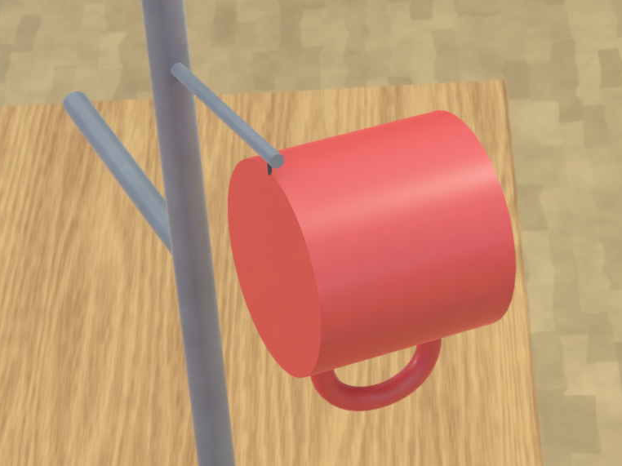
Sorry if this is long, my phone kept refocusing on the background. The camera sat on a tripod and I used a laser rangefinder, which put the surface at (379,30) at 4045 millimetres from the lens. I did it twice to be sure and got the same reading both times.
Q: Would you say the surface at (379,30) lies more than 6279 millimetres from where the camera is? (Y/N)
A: N
